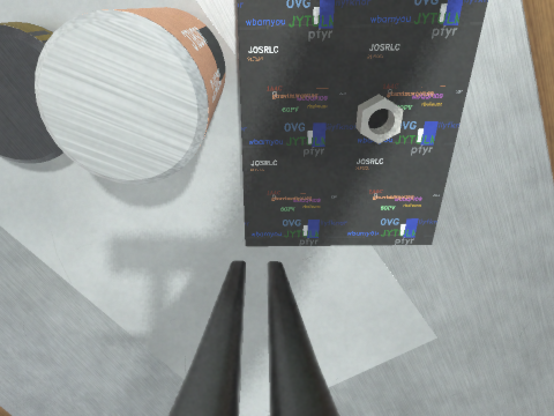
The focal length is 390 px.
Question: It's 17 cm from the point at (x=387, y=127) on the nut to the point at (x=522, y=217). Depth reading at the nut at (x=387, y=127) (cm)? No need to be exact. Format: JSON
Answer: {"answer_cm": 30}

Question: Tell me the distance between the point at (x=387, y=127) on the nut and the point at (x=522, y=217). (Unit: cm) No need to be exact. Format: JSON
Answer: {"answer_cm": 17}

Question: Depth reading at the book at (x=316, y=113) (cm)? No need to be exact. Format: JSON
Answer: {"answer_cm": 30}

